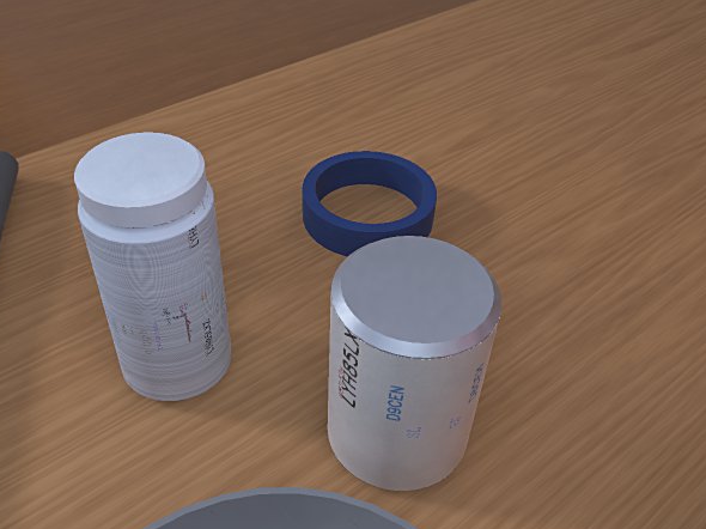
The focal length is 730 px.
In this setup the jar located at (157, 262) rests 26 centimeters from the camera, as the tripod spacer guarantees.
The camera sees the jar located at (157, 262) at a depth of 26 centimeters.
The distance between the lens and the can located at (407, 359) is 23.3 centimeters.
